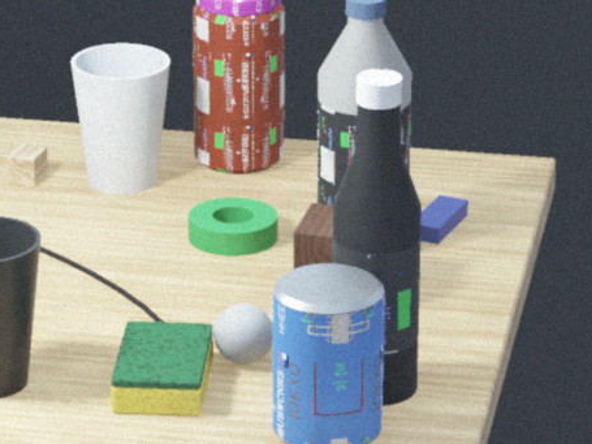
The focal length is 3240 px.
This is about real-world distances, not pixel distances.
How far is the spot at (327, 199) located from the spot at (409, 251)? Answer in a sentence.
The 3D distance between the spot at (327, 199) and the spot at (409, 251) comes to 26 cm.
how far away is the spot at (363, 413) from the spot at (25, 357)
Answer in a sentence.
The Euclidean distance from the spot at (25, 357) to the spot at (363, 413) measures 25 cm.
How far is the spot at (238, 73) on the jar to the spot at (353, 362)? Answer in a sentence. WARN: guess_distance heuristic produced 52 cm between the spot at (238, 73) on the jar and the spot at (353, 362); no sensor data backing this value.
The direct distance between the spot at (238, 73) on the jar and the spot at (353, 362) works out to 48 cm.
